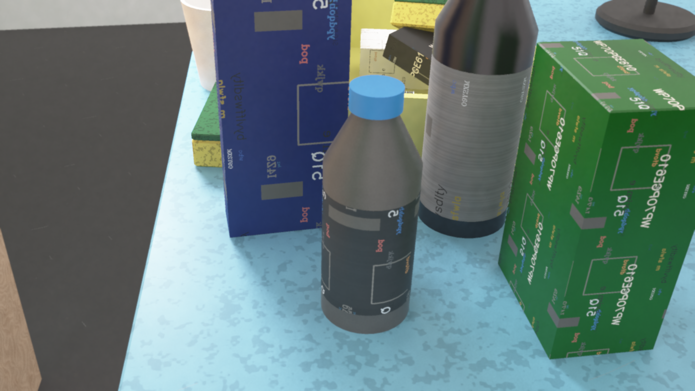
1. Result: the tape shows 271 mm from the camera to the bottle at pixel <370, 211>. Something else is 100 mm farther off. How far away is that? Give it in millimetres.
371
